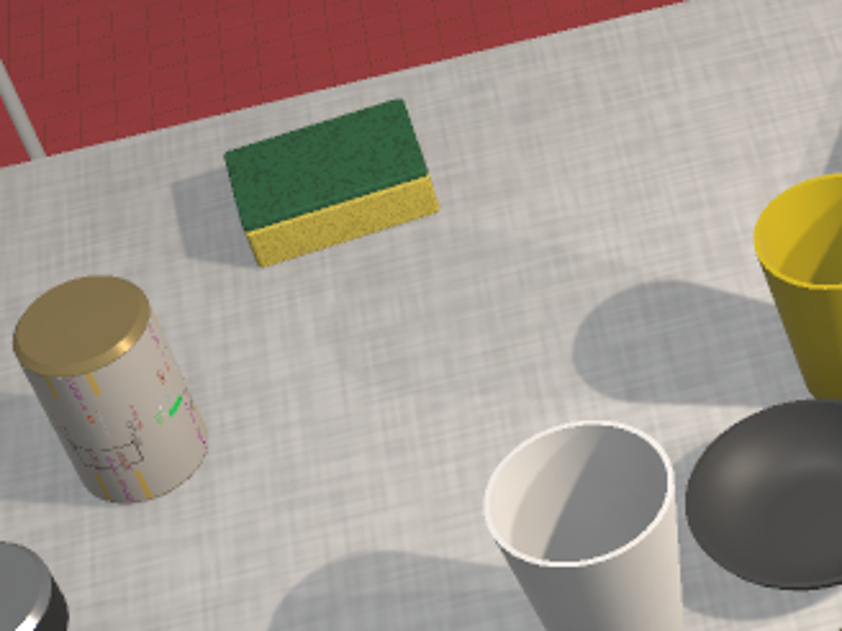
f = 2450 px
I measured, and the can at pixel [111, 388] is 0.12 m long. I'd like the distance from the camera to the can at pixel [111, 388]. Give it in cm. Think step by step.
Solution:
Actual span = 12.0 cm, as given
Edges: (59, 284), (164, 493)
Apparent span = sqrt((164 - 59)**2 + (493 - 284)**2) = 234 px
Depth = focal length * actual span / apparent span = 2450 * 12.0 / 234 = 125.6 cm
